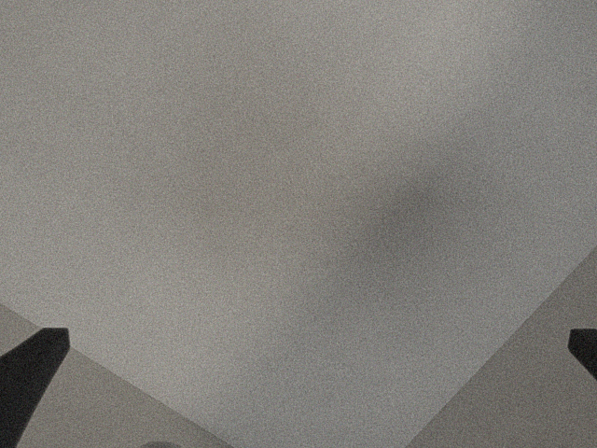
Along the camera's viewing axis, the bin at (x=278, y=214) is 23.2 cm out.
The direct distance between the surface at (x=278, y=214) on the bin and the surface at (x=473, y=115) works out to 8.5 cm.
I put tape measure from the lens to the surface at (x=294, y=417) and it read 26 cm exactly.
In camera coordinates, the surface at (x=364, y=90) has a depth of 22 cm.
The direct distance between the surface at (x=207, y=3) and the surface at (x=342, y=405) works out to 17.8 cm.
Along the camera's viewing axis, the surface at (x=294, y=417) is 26 cm out.
